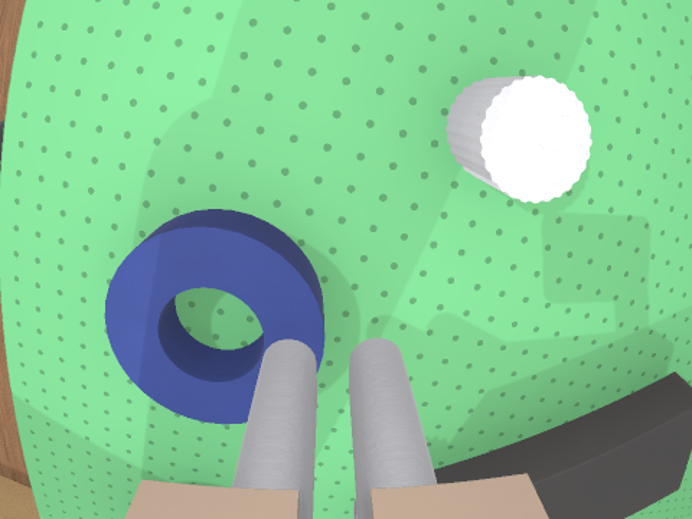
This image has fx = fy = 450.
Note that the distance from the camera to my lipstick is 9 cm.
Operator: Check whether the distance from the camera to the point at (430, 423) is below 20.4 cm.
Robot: Yes.
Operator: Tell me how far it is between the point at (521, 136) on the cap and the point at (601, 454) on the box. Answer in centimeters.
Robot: 13.3 cm.
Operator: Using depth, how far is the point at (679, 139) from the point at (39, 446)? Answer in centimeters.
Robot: 29.9 cm.
